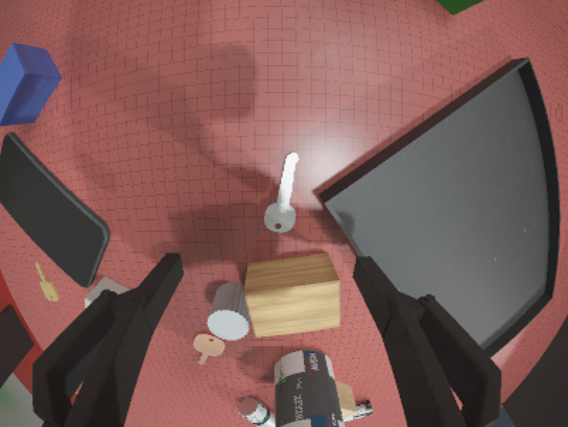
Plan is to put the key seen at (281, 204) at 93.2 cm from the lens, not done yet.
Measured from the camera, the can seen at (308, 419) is 12.8 cm away.
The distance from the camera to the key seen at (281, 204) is 15.3 cm.
